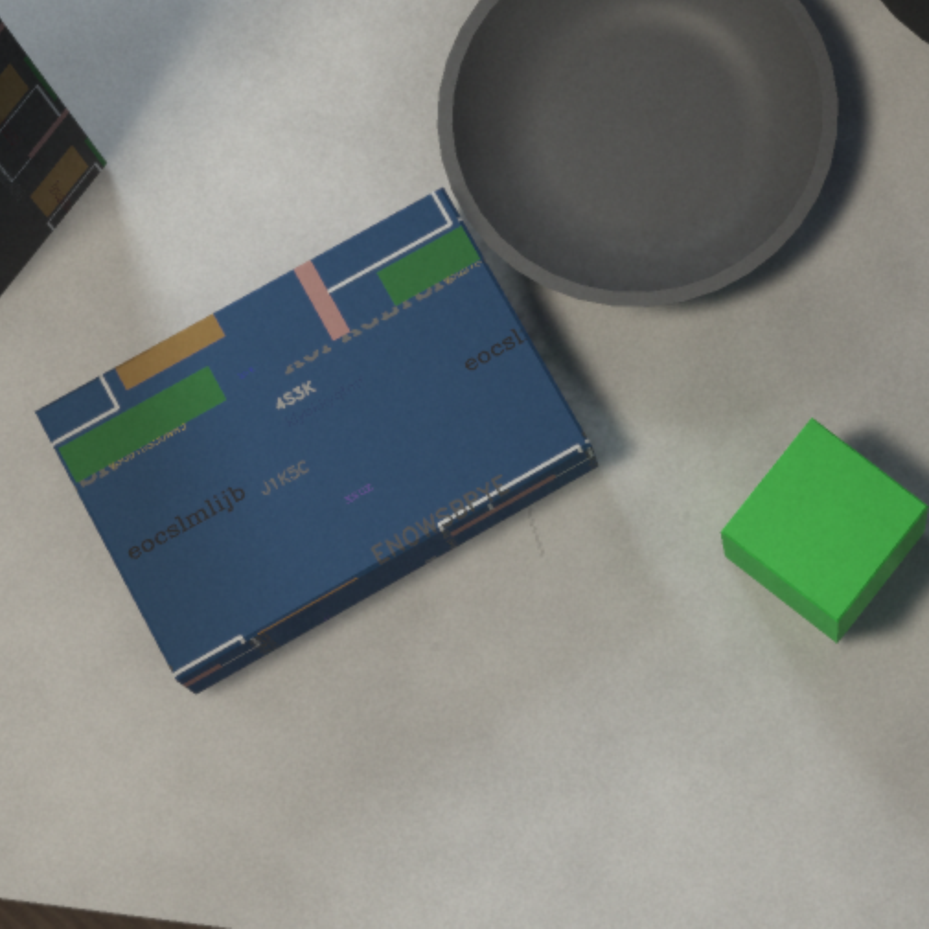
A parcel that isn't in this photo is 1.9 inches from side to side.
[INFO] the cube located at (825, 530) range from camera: 24.3 inches
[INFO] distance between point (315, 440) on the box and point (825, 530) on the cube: 3.9 inches
